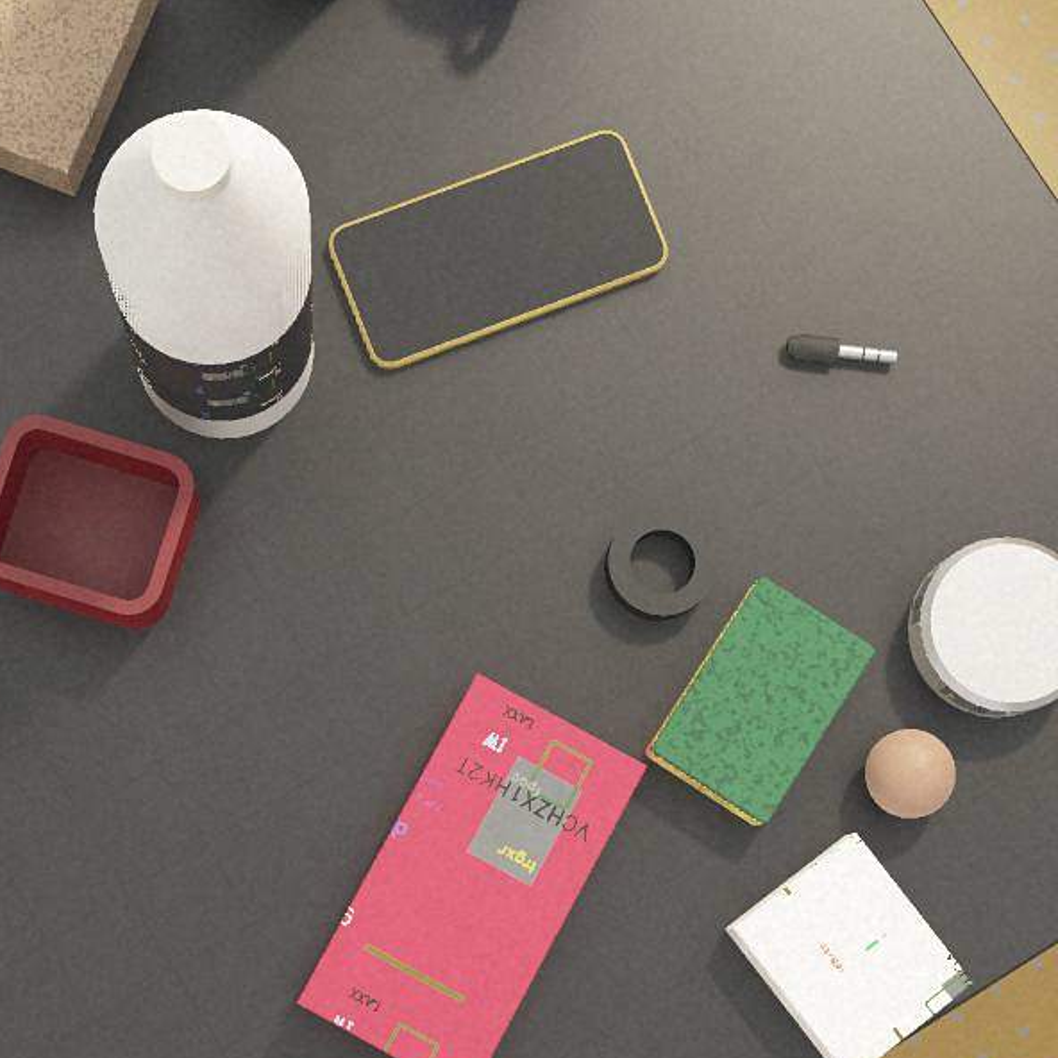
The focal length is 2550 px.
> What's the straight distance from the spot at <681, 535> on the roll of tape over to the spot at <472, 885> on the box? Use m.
0.2 m
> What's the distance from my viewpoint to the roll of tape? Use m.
1.24 m
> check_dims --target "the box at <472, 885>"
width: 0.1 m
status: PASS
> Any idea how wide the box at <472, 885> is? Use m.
0.1 m
